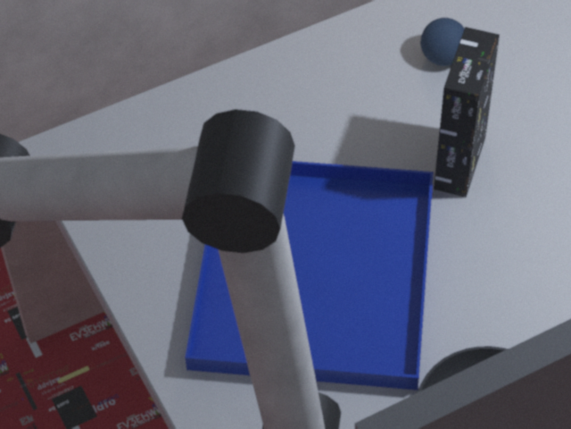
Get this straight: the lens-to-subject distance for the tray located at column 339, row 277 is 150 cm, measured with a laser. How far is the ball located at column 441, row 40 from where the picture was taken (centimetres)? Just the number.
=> 162.7
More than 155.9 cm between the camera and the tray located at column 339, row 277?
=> No
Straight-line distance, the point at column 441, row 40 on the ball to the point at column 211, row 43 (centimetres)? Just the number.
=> 44.5
